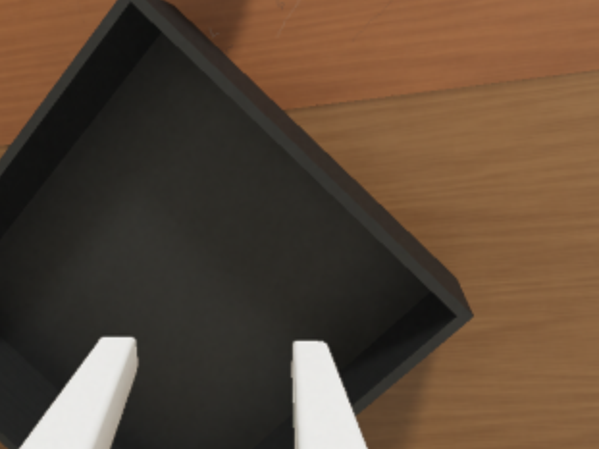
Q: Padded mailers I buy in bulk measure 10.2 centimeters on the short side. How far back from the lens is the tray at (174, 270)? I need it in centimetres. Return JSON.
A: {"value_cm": 25.6}
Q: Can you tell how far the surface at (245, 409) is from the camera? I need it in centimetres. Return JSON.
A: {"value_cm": 26.6}
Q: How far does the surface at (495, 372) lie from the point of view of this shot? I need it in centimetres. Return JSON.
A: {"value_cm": 25.1}
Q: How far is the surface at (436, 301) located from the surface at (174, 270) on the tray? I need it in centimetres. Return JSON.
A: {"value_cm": 11.5}
